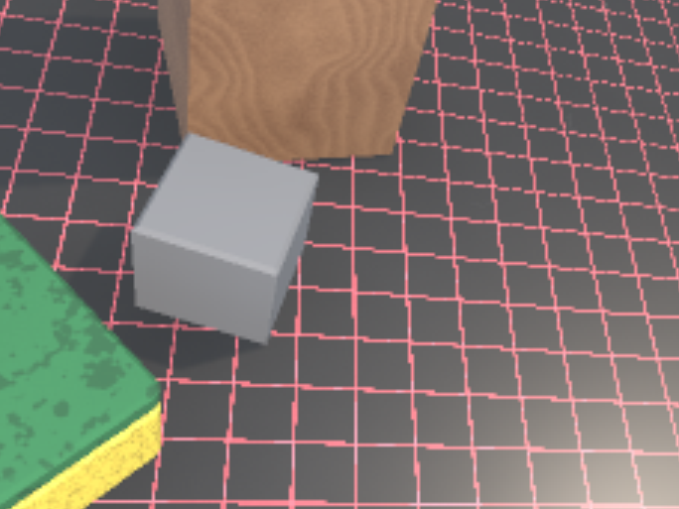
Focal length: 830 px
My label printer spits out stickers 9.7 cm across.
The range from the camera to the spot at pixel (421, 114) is 25.7 cm.
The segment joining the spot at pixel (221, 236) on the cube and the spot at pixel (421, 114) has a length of 9.9 cm.
